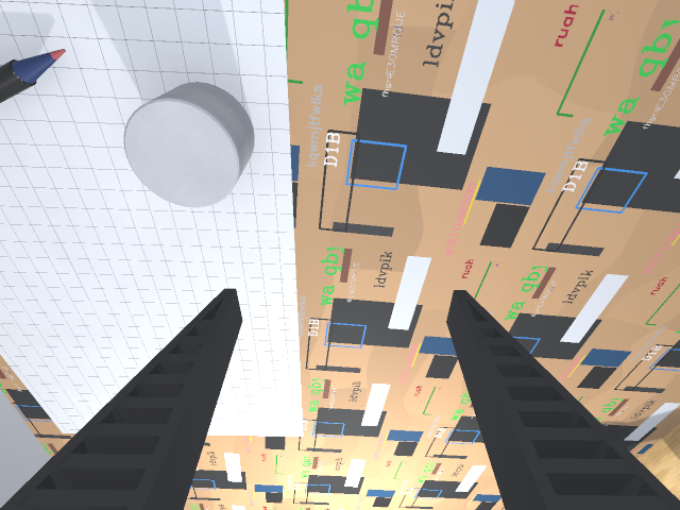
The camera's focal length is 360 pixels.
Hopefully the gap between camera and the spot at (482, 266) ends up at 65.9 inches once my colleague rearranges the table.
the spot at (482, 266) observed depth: 11 inches
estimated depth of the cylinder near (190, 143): 7 inches
